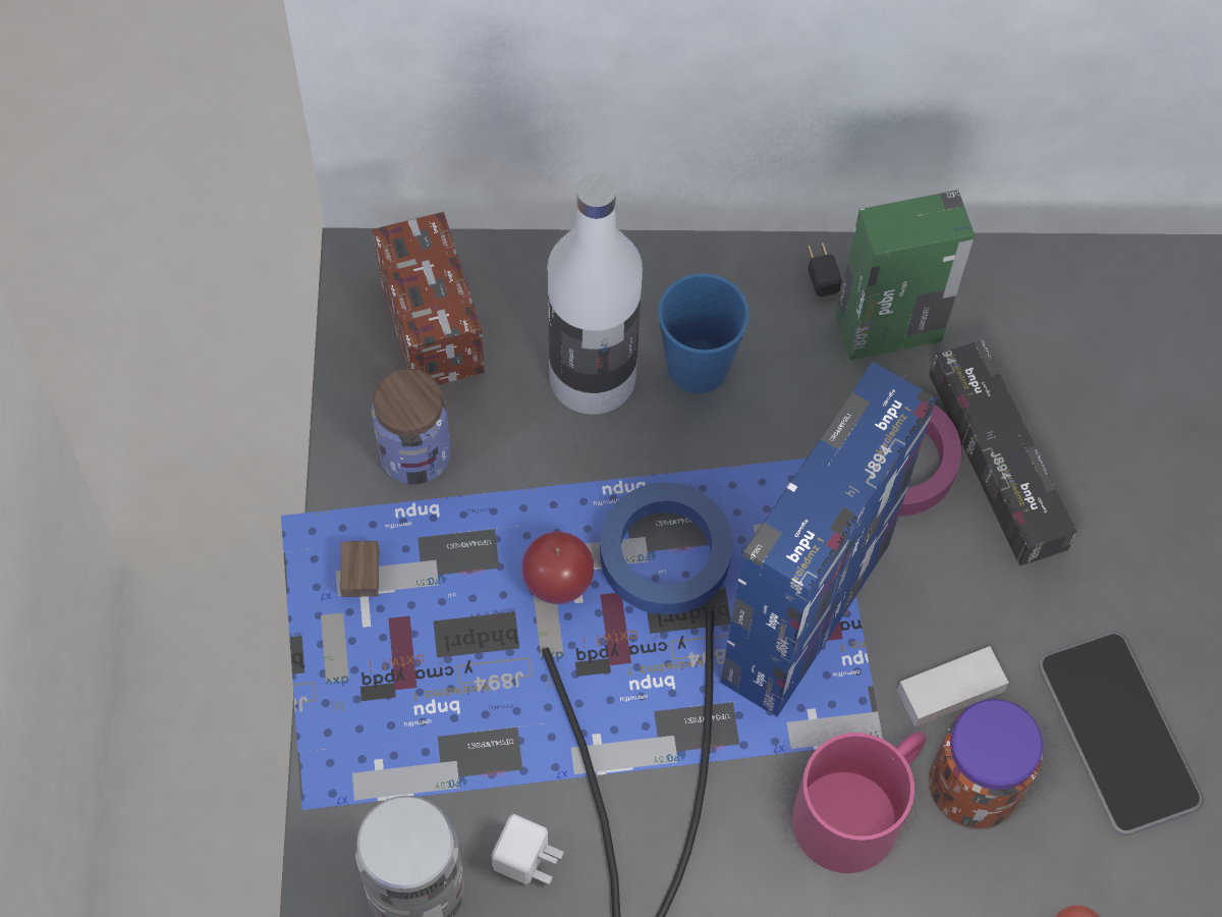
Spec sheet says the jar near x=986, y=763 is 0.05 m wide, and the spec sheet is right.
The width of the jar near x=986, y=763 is 0.05 m.
